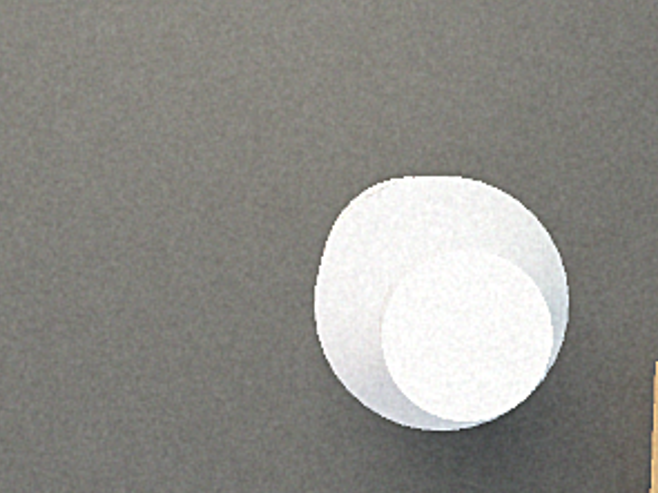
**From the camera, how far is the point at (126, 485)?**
11.6 in

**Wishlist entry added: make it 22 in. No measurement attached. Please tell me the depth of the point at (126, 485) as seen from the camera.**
11.6 in

